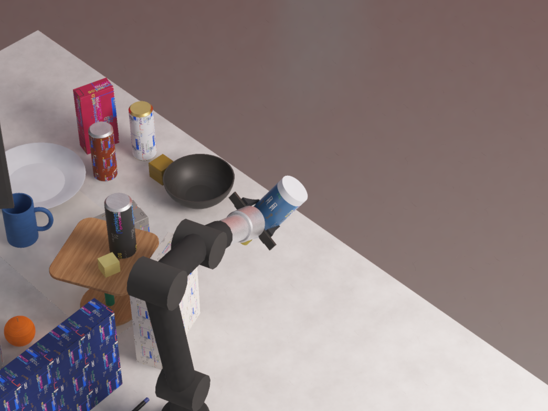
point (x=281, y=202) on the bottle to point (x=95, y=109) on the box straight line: 66 centimetres.
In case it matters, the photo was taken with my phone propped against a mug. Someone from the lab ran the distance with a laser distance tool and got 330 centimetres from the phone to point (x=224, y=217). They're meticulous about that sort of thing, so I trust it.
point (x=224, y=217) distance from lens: 330 centimetres.
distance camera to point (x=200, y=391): 280 centimetres.
